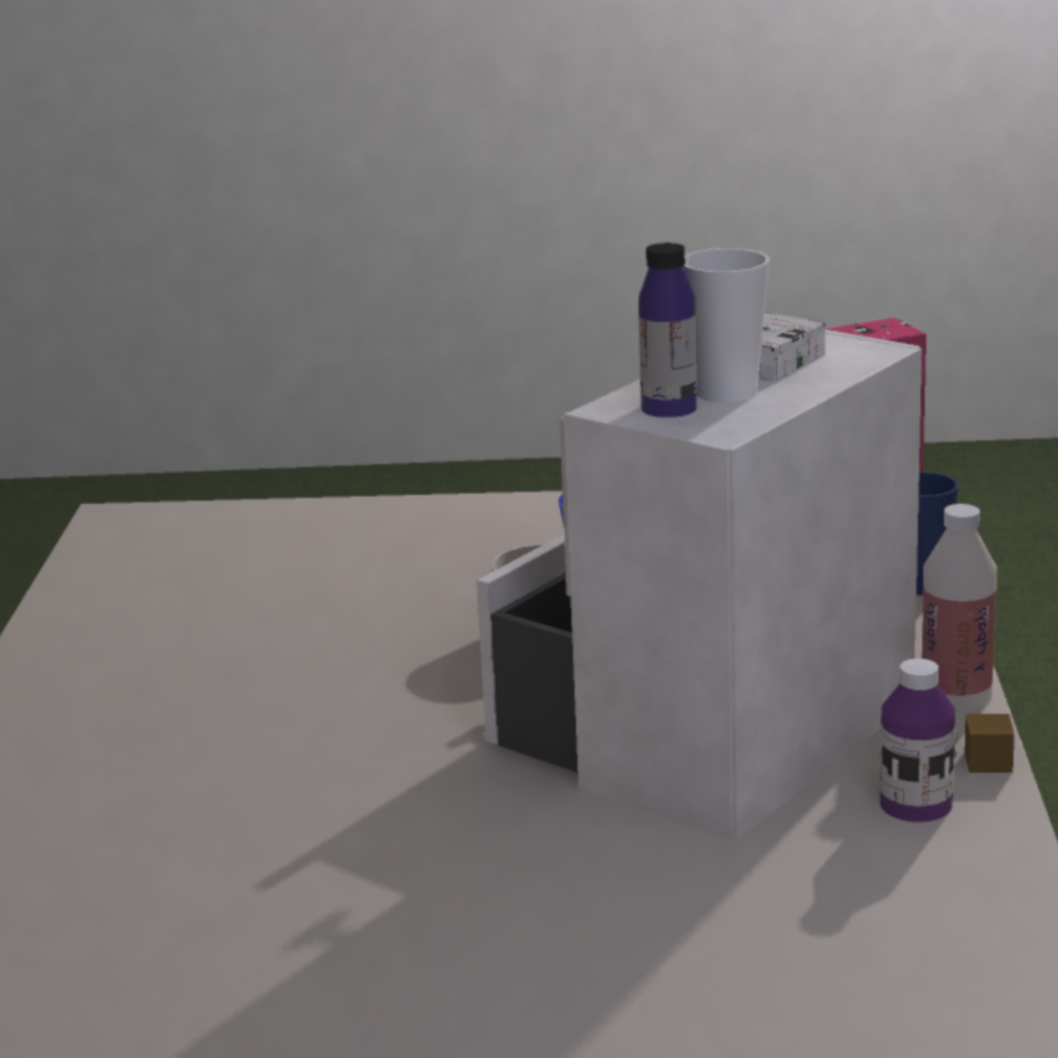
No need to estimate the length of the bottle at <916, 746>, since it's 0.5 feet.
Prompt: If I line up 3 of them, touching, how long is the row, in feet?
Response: 1.5 feet.

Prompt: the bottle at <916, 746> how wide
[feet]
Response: Roughly 0.2 feet.

